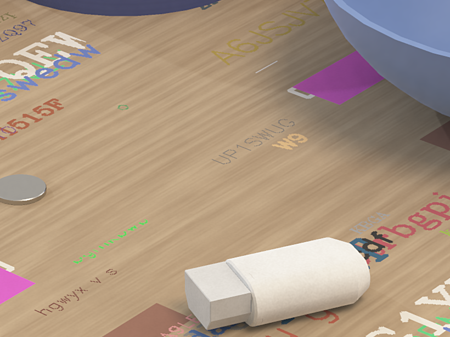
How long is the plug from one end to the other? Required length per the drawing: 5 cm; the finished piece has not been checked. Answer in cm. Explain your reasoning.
Depth ≈ 88.0 cm
Endpoints: (187, 304), (367, 264)
Size in the image = √((367 − 187)² + (304 − 264)²) = 184 px
Focal length ≈ 2810 px
Physical size = depth × size in the image ÷ focal length = 88.0 × 184 ÷ 2810 = 5.8 cm
